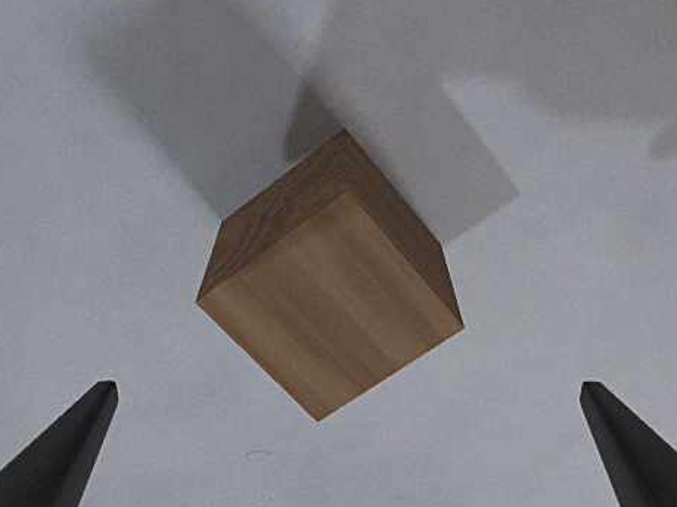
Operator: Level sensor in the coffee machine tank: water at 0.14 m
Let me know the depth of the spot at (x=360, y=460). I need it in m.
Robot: 0.219 m
